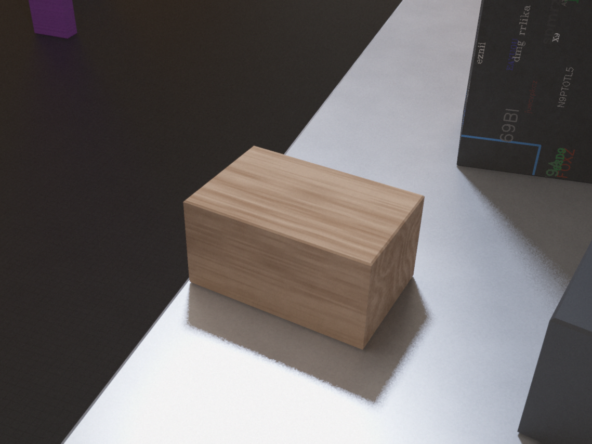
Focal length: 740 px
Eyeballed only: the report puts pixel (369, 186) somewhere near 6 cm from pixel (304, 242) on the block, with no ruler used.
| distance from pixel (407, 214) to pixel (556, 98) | 10 cm |
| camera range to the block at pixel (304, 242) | 20 cm |
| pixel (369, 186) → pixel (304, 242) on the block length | 4 cm |
